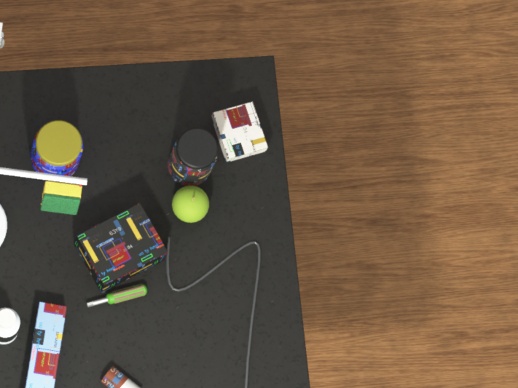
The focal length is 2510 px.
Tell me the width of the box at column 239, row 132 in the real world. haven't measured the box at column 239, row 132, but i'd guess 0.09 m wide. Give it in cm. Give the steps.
Distance: about 423.5 cm
Edge pixels: (218, 139), (259, 125)
Size in the image = sqrt((259 - 218)^2 + (139 - 125)^2) = 43 px
Actual size = distance * size in the image / focal length = 423.5 * 43 / 2510 = 7.3 cm
